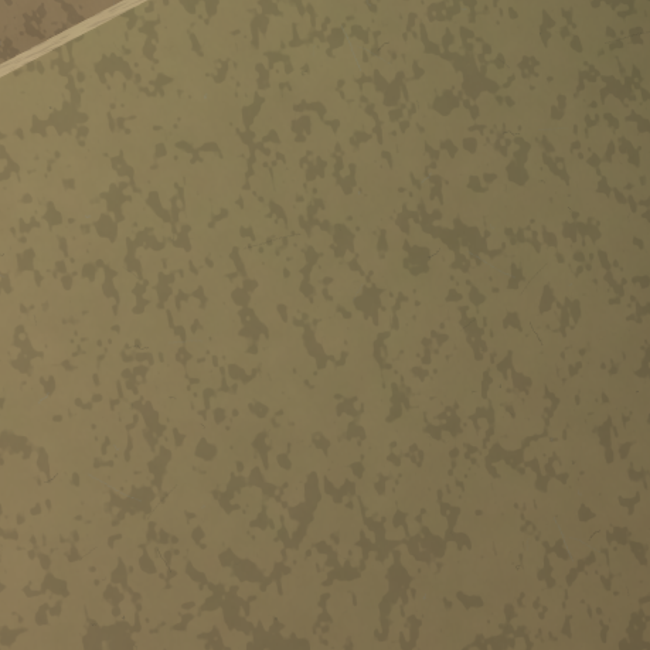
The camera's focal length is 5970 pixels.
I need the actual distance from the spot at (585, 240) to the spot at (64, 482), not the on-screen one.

approx. 3.4 in

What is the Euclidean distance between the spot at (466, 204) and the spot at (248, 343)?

approx. 1.5 in

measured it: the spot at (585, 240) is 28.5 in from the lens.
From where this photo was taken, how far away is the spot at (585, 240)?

28.5 in

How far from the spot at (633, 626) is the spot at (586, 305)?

approx. 1.5 in

